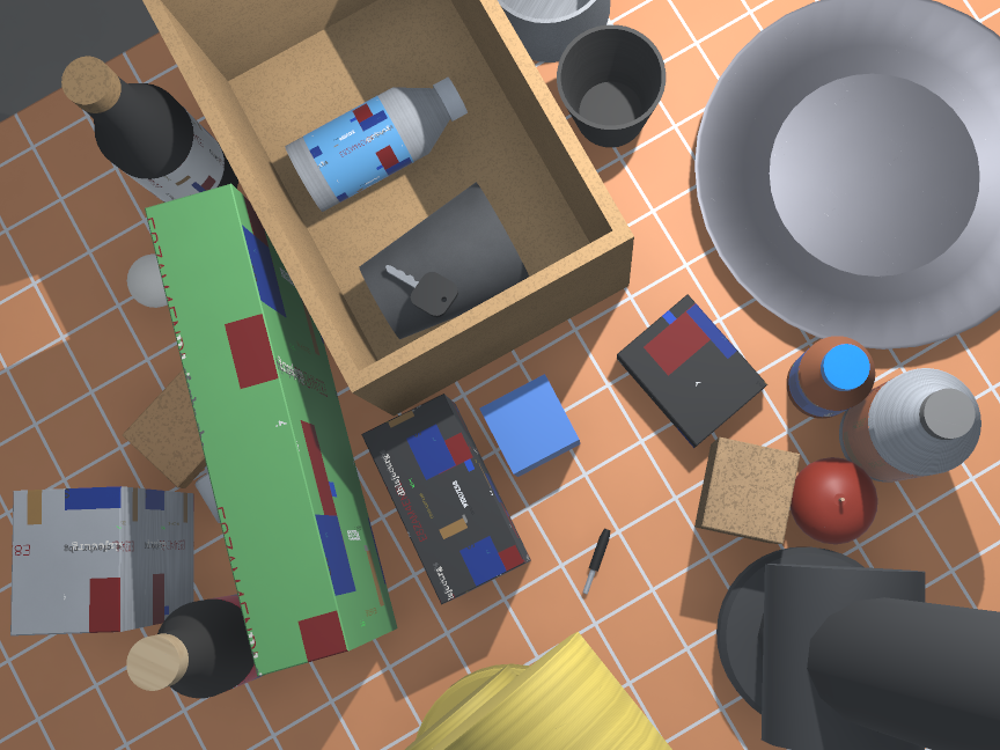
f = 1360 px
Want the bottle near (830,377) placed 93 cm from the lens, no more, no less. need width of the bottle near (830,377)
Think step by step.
Depth ≈ 91.4 cm
Edges: (806, 351), (855, 405)
Size in pixels = sqrt((855 - 806)^2 + (405 - 351)^2) = 73 px
Actual size = depth * size in pixels / focal length = 91.4 * 73 / 1360 = 4.9 cm
